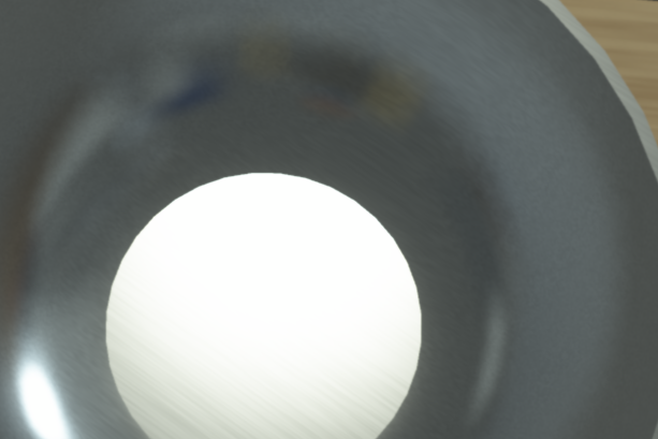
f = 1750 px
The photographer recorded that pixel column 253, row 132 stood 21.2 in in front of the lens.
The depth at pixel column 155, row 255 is 21 in.
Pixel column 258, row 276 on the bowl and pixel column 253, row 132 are 1.8 in apart.
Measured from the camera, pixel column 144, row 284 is 20.9 in away.
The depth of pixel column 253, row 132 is 21.2 in.
